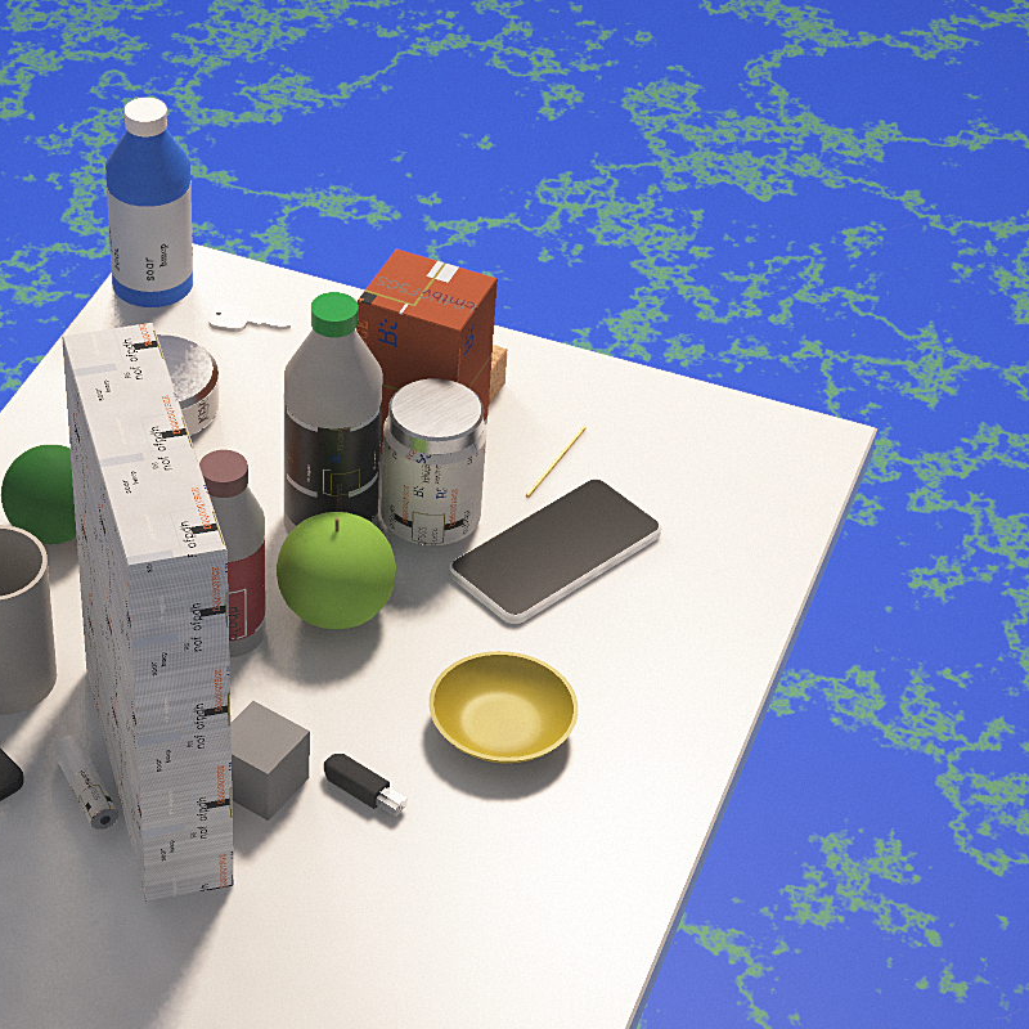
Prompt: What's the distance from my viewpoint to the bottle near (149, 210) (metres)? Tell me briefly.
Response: Its depth is about 1.87 m.

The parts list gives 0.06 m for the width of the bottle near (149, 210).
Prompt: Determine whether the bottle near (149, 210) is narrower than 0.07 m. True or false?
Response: true

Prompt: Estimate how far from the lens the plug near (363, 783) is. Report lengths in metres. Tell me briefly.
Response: 1.59 m from the camera.

